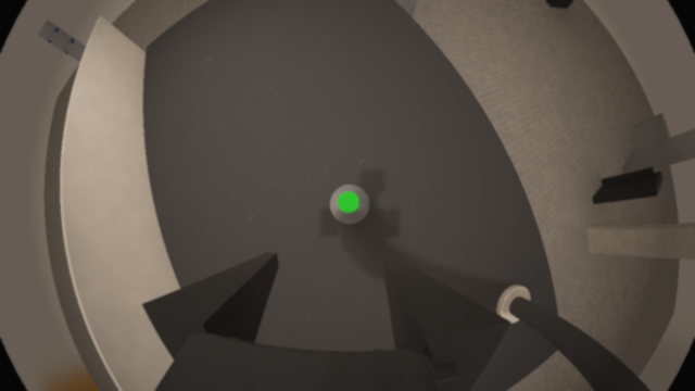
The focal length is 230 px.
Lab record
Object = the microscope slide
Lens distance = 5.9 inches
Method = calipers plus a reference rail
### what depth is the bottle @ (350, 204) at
Approximately 12.8 inches.

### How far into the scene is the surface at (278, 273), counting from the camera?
Approximately 17.4 inches.

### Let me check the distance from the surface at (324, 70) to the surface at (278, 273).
Approximately 18.1 inches.

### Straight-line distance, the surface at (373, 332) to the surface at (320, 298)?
Approximately 5.2 inches.

